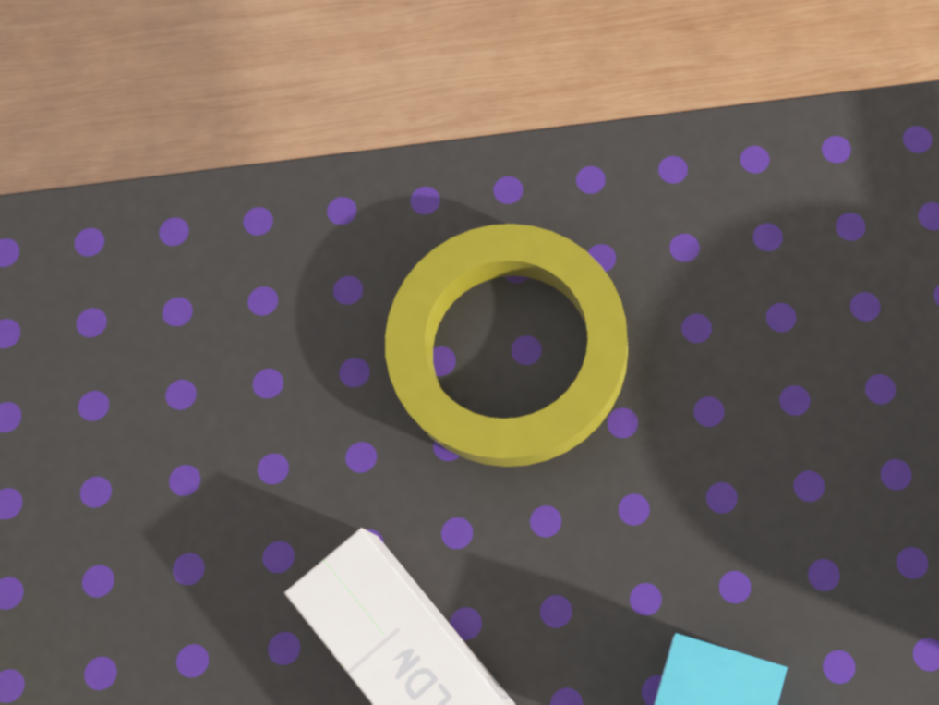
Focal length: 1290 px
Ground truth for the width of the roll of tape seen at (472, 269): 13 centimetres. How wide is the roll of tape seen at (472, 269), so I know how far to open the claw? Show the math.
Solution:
Actual size = 13.0 cm, as given
So the width is 13.0 cm.
